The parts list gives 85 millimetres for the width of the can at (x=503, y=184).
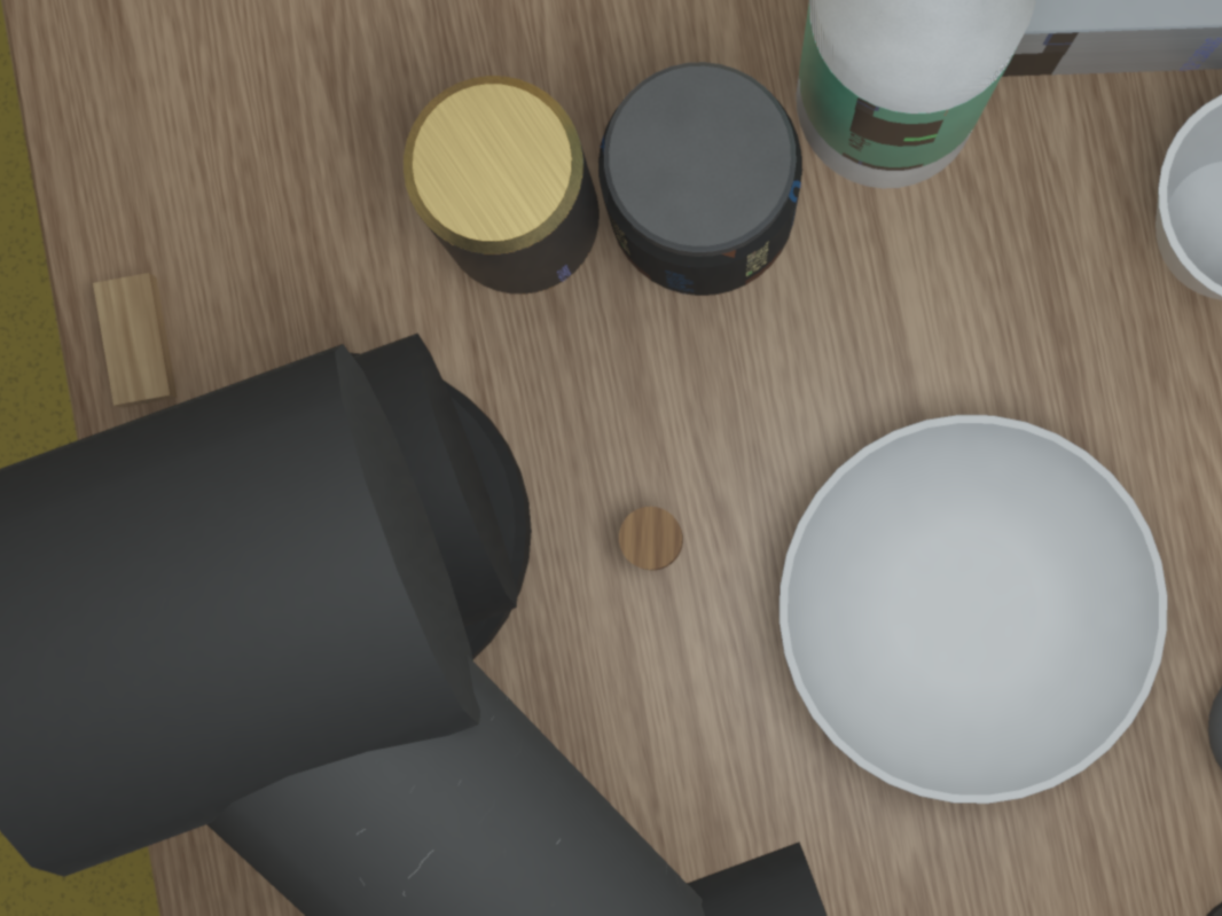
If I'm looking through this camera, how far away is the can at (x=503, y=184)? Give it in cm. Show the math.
Actual span ≈ 8.5 cm, as given
Endpoints: (418, 214), (585, 158)
Span in pixels = √((585 − 418)² + (214 − 158)²) = 176 px
Focal length ≈ 2320 px
Depth = focal length × actual span / span in pixels = 2320 × 8.5 / 176 = 112.0 cm
